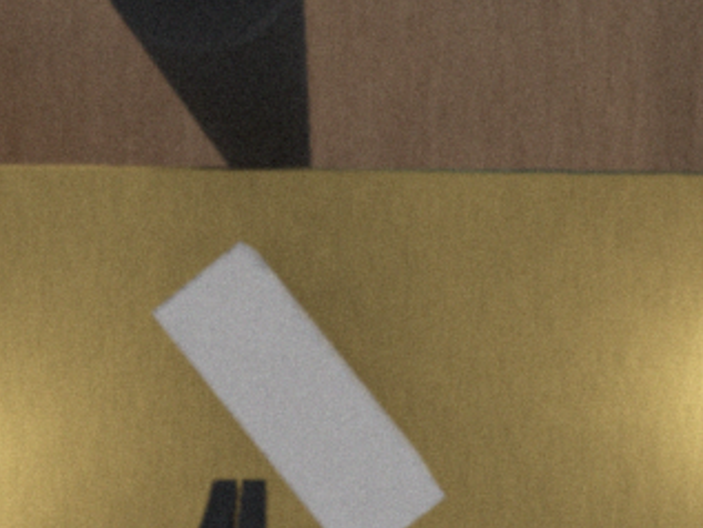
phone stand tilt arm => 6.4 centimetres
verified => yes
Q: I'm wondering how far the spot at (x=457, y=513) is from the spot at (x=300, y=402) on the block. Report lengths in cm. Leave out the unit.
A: 11.3
